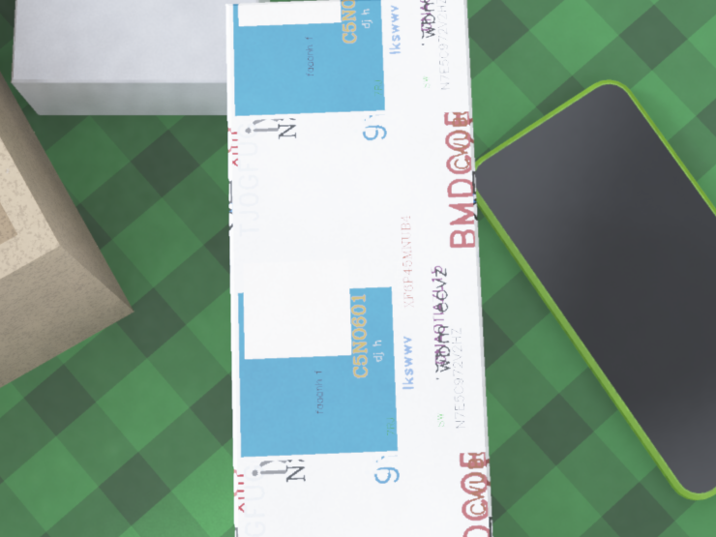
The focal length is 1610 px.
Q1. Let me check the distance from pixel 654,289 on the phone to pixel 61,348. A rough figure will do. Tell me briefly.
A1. Roughly 21 centimetres in a straight line.

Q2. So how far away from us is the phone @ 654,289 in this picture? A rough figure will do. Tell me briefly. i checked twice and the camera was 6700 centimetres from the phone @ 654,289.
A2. I think there's been a mix-up: it looks like 56 centimetres, not 6700 centimetres.

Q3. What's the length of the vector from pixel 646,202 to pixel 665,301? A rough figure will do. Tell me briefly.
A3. I'd say 4 centimetres.

